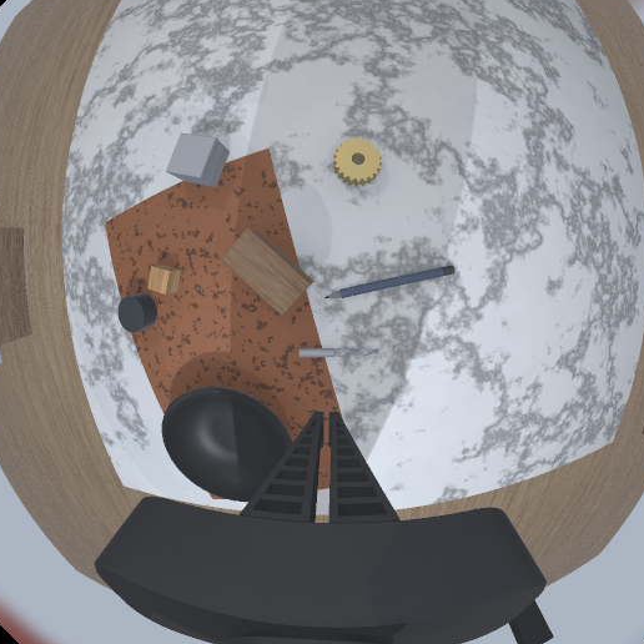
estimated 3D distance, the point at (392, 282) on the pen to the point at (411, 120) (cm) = 19.2
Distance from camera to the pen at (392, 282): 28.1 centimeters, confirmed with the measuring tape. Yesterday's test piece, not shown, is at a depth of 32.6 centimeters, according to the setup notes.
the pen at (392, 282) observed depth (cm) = 28.1
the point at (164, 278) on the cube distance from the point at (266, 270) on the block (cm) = 12.4
